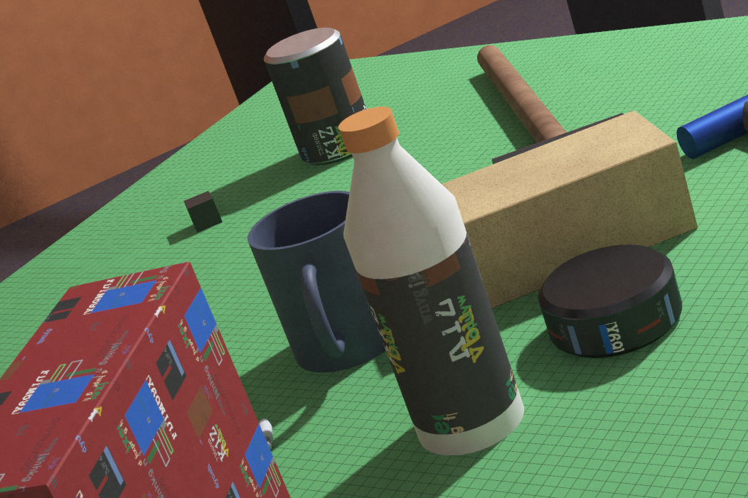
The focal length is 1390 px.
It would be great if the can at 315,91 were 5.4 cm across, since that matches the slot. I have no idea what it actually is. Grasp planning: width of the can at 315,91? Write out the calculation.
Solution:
Distance from the camera ≈ 127.4 cm
Endpoints: (283, 110), (357, 83)
Apparent size = sqrt((357 - 283)^2 + (110 - 83)^2) = 79 px
Actual size = distance from the camera * apparent size / focal length = 127.4 * 79 / 1390 = 7.2 cm
